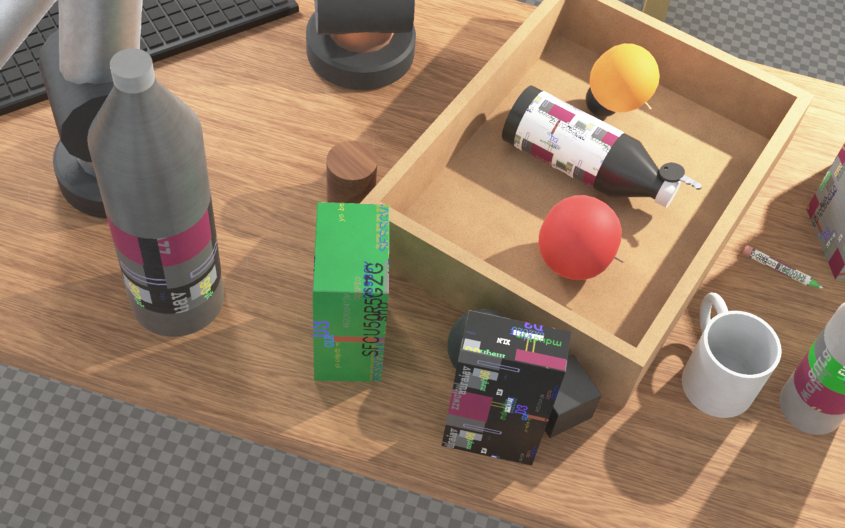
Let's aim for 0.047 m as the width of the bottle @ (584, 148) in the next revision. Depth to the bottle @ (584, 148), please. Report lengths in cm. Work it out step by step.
Actual size ≈ 6.4 cm
Edges: (578, 180), (607, 124)
Size in the image = √((607 − 578)² + (180 − 124)²) = 63 px
Focal length ≈ 1120 px
Depth = focal length × actual size / size in the image = 1120 × 6.4 / 63 = 113.8 cm
